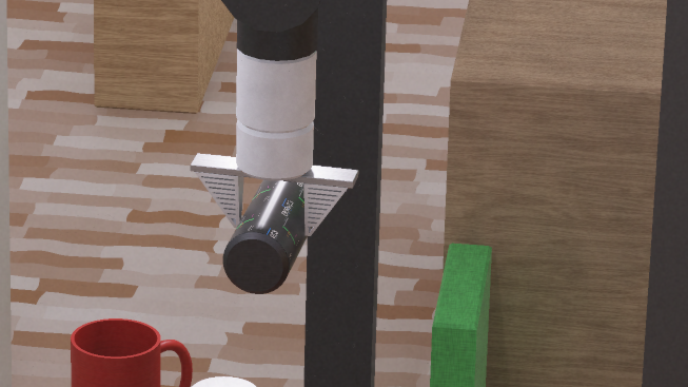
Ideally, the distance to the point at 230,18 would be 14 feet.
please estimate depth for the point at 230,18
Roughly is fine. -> 19 feet
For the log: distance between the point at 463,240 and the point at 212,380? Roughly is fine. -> 5 feet
